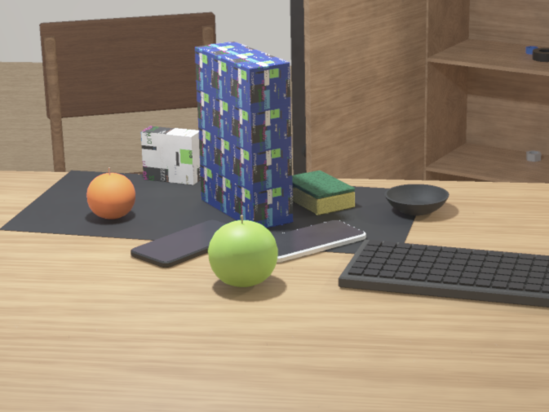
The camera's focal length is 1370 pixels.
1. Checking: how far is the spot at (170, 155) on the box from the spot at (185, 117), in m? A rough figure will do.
Roughly 3.6 meters
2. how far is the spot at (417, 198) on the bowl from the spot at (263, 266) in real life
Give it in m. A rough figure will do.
Roughly 0.4 meters
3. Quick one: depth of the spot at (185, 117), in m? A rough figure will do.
Roughly 5.6 meters
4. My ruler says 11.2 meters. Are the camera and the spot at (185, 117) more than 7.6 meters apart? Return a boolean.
True
